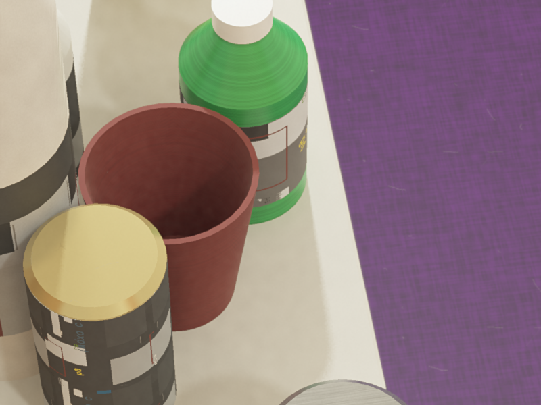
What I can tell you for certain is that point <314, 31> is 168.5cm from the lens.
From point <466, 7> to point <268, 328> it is 90.3cm.
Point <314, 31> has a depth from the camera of 168.5cm.
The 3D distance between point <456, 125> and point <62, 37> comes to 84.7cm.
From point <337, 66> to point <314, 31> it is 3.9cm.
